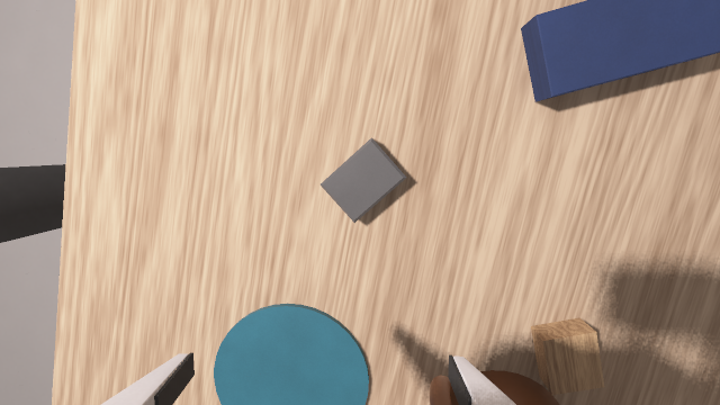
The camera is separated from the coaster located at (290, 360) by 23 cm.
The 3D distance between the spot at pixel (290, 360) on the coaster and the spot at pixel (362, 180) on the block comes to 12.3 cm.
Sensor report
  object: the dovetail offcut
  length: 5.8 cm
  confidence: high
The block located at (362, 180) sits 20 cm from the camera.
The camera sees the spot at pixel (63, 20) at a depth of 99.9 cm.
